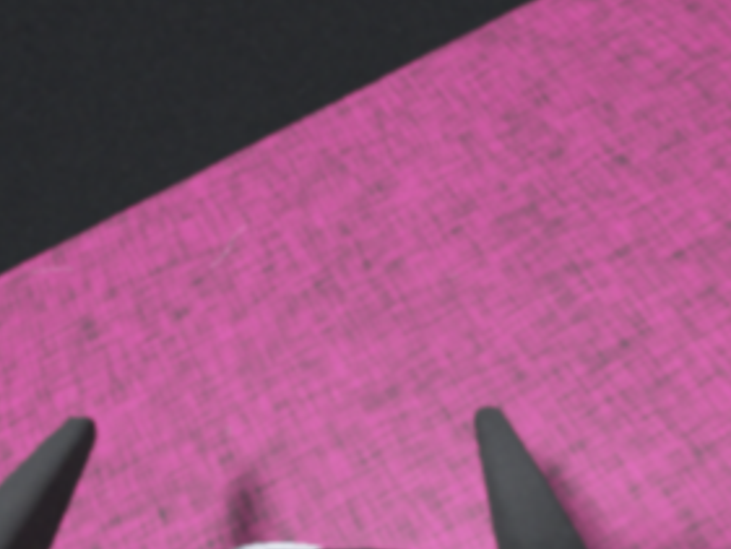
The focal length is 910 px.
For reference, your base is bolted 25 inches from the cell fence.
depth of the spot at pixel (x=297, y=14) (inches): 59.3
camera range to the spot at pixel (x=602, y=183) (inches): 13
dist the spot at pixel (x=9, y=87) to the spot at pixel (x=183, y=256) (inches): 52.9
